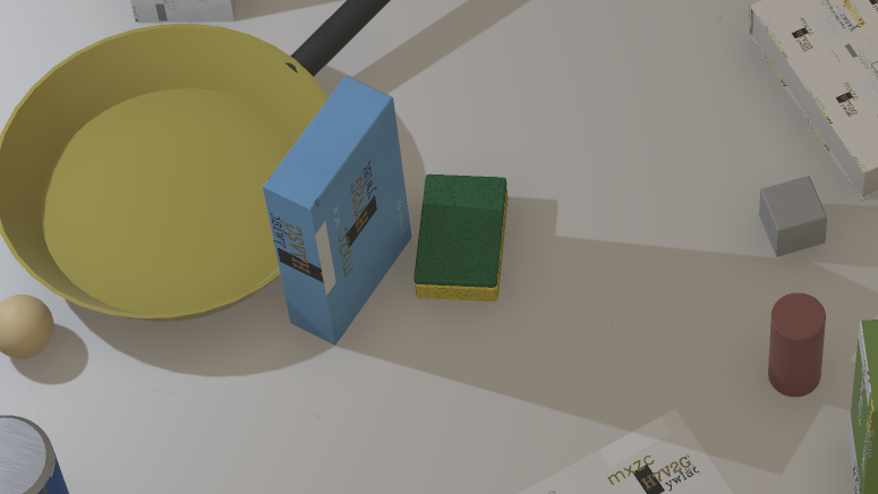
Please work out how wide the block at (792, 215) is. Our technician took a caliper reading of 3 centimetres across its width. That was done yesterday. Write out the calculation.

Real size = 3.0 cm (given)
Answer: 3.0 cm
